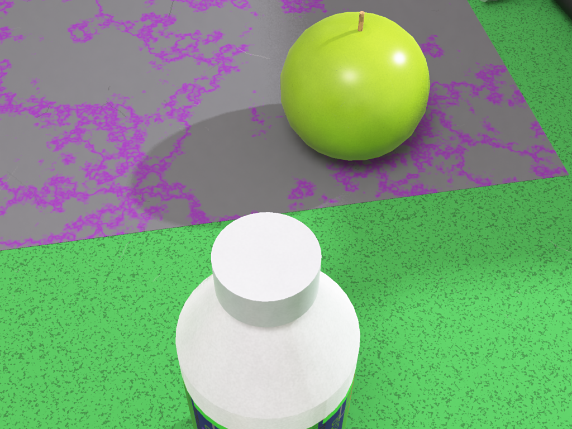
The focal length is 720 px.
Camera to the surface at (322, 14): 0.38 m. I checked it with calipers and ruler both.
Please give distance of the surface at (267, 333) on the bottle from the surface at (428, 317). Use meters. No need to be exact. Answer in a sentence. As the crow flies, the surface at (267, 333) on the bottle to the surface at (428, 317) is 0.12 m.
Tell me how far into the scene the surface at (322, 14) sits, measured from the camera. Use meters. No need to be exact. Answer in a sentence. The camera is separated from the surface at (322, 14) by 0.38 m.
